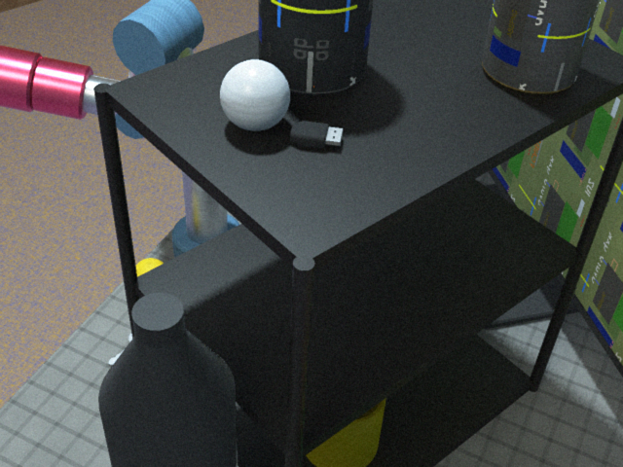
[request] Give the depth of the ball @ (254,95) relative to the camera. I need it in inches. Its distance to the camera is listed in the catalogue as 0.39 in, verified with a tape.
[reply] About 19.5 in, going by the photo. Is 0.39 in a typo?
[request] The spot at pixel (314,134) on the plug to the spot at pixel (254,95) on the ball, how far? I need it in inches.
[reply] 1.7 in
